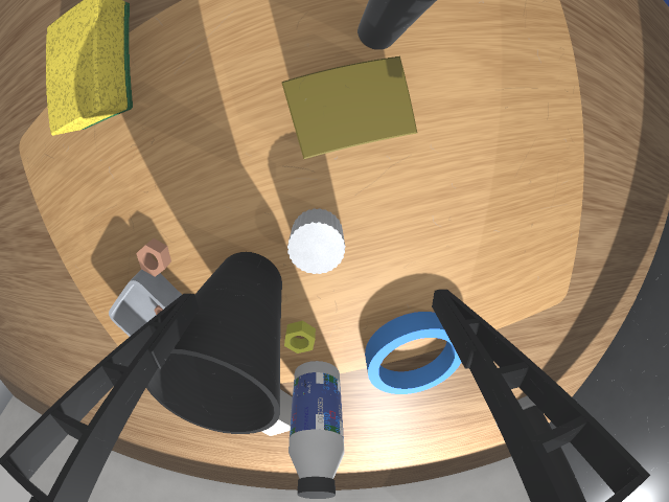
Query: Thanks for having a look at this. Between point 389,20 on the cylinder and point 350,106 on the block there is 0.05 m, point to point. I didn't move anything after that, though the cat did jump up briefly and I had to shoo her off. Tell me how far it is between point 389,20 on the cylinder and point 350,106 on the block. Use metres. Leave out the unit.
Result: 0.05
